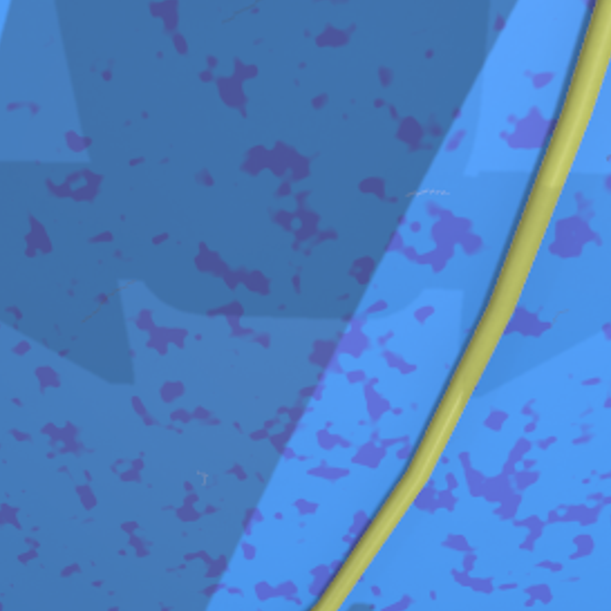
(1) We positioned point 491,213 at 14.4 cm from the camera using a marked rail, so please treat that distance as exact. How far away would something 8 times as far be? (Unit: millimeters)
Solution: 1152 mm
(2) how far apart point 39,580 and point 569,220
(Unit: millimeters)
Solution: approx. 140 mm
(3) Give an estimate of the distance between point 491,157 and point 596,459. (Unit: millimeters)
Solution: approx. 68 mm
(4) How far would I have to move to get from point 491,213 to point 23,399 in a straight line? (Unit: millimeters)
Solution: approx. 100 mm
